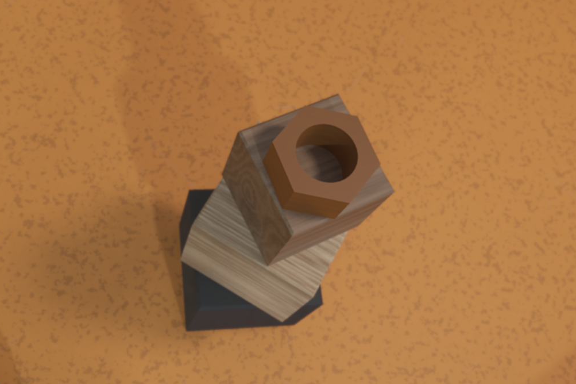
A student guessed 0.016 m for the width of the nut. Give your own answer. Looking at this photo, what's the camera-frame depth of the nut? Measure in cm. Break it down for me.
True size ≈ 3.1 cm
Opposite edges: (281, 205), (358, 118)
Size in pixels = √((358 - 281)² + (205 - 118)²) = 116 px
Focal length ≈ 690 px
Distance from the camera = focal length · true size / size in pixels = 690 · 3.1 / 116 = 18.4 cm
